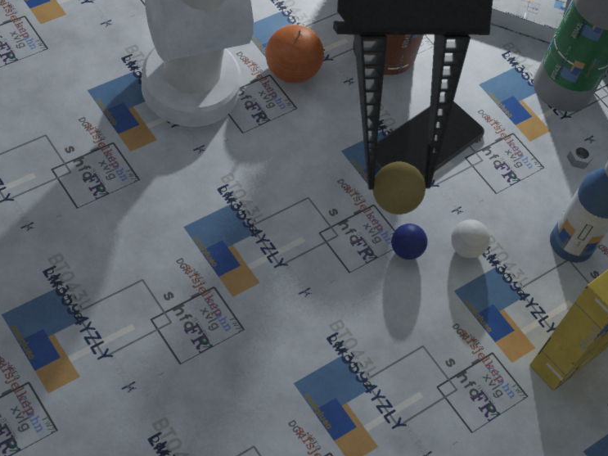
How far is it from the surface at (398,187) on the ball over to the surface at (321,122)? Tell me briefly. About 525 mm, straight-line.
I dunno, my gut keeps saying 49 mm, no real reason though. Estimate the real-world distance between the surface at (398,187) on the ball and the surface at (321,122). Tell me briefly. Roughly 525 mm in a straight line.
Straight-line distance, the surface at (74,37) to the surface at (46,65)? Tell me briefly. 56 mm or so.
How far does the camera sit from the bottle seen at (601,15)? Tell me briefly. Estimated at 1286 mm.
